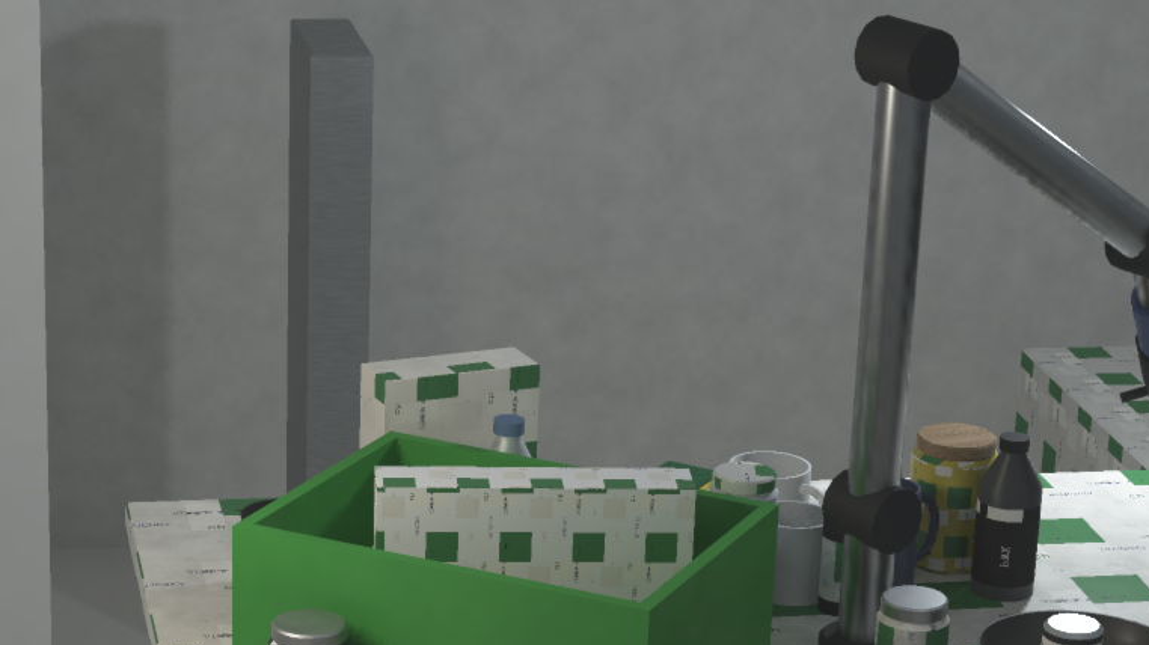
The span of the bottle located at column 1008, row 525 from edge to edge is 0.06 m.
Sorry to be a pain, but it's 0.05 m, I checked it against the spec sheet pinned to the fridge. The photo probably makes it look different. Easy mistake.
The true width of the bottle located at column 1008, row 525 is 0.05 m.
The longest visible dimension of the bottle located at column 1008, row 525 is 0.14 m.
